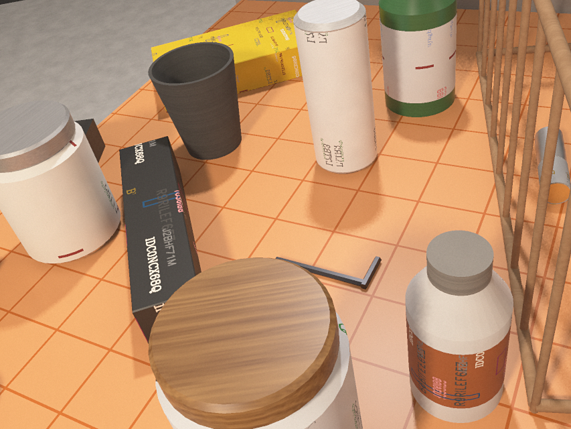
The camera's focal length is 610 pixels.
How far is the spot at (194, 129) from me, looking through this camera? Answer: The depth is 531 mm.
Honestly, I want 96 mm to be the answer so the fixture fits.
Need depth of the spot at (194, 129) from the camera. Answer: It's about 531 mm away.
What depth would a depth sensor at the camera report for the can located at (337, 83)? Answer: About 448 mm.
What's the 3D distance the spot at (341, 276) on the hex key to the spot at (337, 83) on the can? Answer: Around 143 mm.
